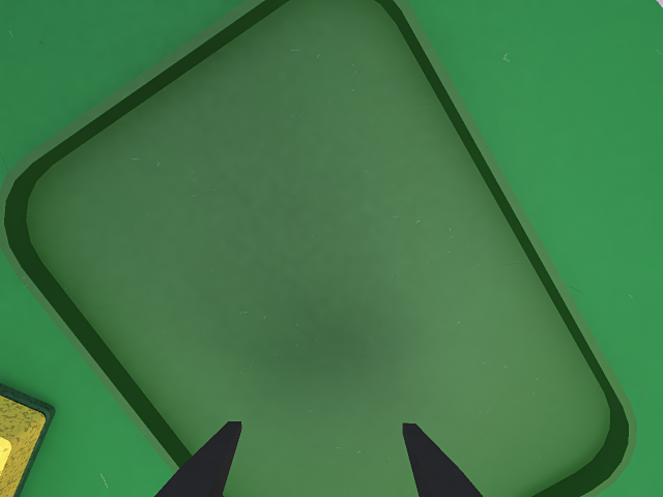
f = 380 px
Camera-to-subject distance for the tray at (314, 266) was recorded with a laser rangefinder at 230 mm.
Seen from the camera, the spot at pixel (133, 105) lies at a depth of 211 mm.
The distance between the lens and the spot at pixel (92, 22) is 211 mm.
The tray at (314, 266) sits 230 mm from the camera.
